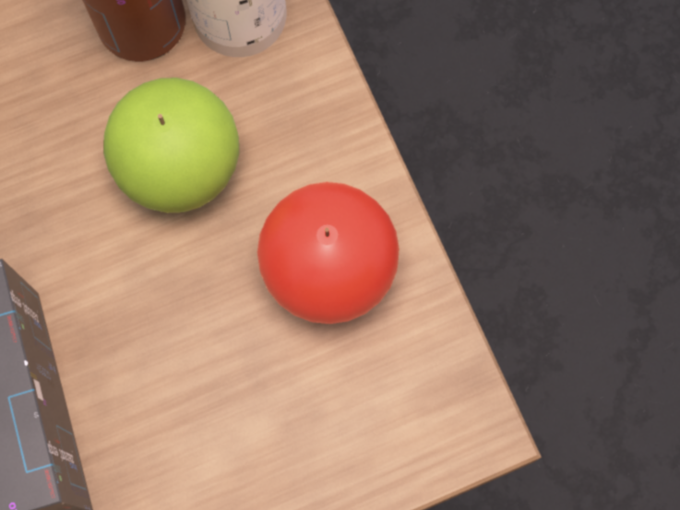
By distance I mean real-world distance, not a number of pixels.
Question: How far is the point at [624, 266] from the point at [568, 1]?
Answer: about 13.8 inches

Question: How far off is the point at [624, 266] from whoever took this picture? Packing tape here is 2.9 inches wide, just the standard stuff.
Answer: about 58.2 inches

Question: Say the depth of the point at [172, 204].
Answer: about 26.3 inches

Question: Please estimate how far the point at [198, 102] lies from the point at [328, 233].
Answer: about 4.1 inches

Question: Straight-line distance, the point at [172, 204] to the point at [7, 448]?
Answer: about 6.1 inches

